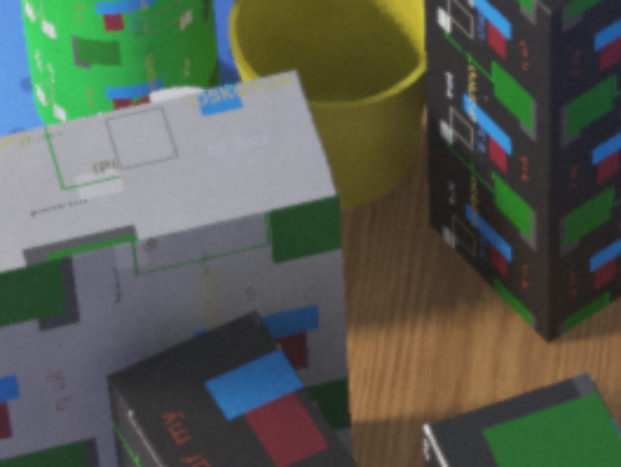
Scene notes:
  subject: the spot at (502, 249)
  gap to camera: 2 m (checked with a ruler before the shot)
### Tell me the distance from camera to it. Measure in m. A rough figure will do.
2 m

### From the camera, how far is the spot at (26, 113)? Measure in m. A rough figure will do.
Approximately 2.1 m

